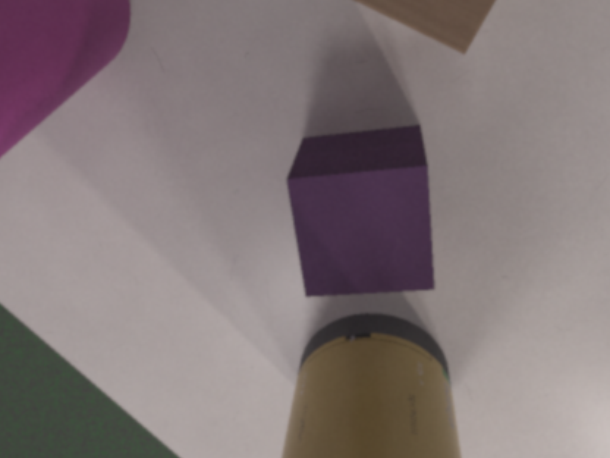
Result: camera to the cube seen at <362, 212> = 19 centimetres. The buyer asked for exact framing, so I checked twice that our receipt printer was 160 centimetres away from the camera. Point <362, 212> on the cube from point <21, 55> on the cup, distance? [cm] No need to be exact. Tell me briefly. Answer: Straight line: 10 centimetres.
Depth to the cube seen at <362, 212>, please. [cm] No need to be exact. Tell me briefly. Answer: Depth: 19 centimetres.
